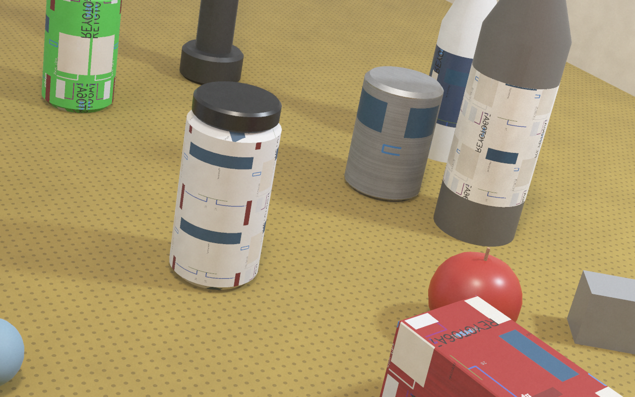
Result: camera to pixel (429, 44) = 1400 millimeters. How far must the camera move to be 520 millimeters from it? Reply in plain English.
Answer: Going by the figure you gave, it's 880 millimeters.
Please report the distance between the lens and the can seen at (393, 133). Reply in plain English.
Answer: 878 millimeters.
